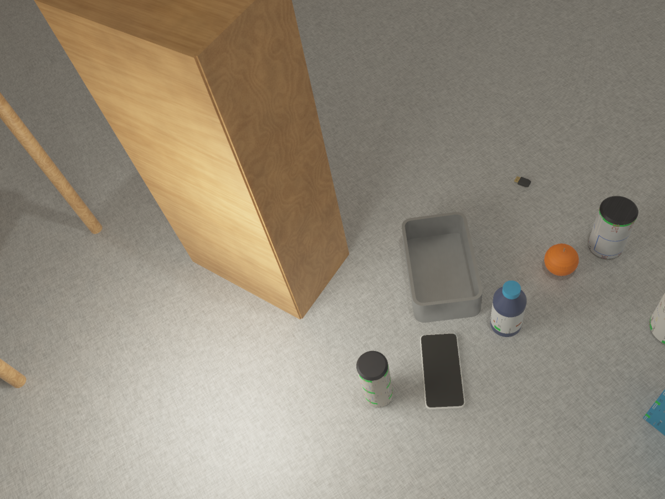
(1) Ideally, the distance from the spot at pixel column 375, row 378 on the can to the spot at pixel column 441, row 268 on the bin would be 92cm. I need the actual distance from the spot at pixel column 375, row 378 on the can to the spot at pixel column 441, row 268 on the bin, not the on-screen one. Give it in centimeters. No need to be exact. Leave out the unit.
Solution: 34
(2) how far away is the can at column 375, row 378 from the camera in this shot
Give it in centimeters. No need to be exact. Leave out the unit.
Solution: 103
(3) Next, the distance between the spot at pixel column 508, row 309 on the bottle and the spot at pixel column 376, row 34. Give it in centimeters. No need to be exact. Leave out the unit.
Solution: 94
